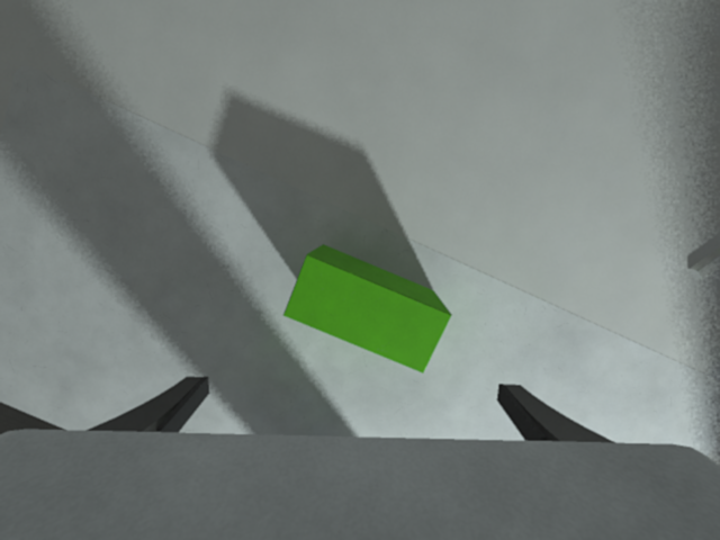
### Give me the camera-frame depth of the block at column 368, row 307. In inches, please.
8.6 inches

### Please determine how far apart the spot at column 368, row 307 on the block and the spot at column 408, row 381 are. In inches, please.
4.8 inches

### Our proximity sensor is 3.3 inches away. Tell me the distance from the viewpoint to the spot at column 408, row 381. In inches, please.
11.9 inches

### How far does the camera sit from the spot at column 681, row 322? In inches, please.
11.1 inches

